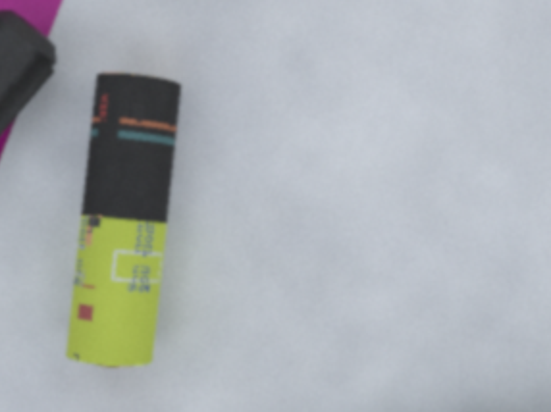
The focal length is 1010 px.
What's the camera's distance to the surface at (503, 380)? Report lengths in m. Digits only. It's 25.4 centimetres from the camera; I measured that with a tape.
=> 0.254
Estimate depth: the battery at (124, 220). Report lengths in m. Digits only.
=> 0.243
